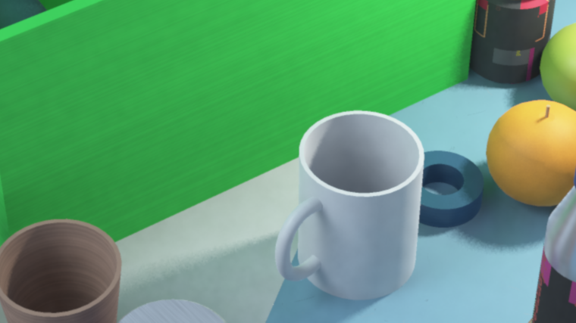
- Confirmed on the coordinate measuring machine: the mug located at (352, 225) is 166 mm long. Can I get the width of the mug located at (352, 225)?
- 106 mm.
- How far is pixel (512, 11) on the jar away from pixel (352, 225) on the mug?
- 327 mm.
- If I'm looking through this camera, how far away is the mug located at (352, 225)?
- 1346 mm.
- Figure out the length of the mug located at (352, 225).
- 166 mm.
